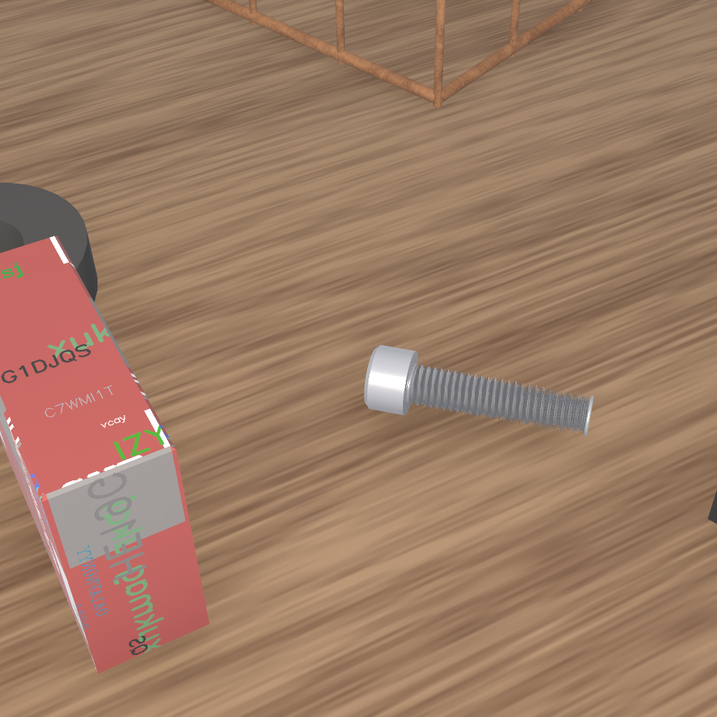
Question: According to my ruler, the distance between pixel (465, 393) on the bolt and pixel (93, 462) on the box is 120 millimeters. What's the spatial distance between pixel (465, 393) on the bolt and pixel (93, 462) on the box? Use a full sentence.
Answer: The straight-line distance between pixel (465, 393) on the bolt and pixel (93, 462) on the box is 120 millimeters.

